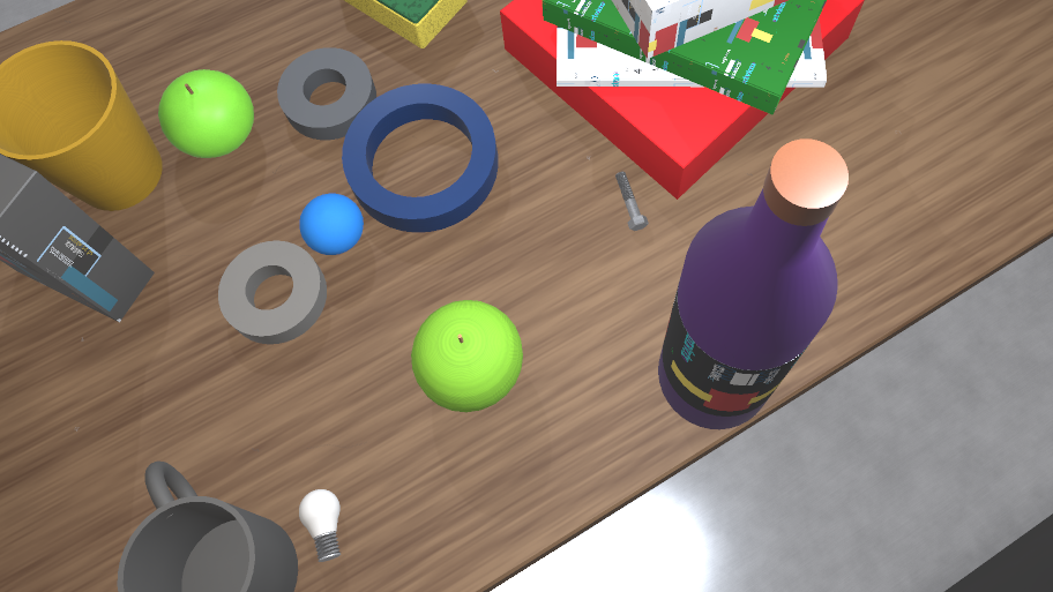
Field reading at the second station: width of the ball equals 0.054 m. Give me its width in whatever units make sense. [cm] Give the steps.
True span = 5.4 cm (from the question)
Answer: 5.4 cm
